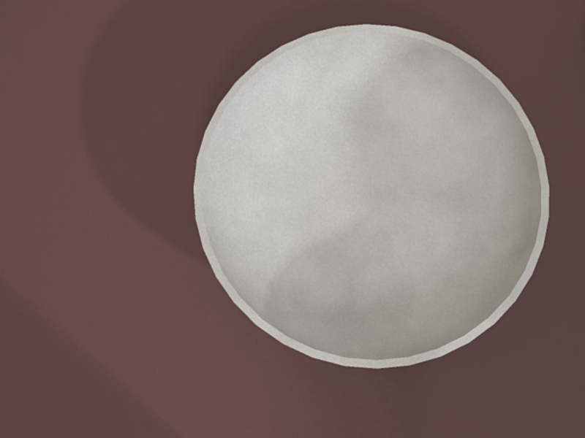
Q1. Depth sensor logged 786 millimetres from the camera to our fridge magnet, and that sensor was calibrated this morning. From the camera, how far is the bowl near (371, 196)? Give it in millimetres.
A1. 317 millimetres

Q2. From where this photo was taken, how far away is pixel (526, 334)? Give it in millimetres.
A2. 308 millimetres

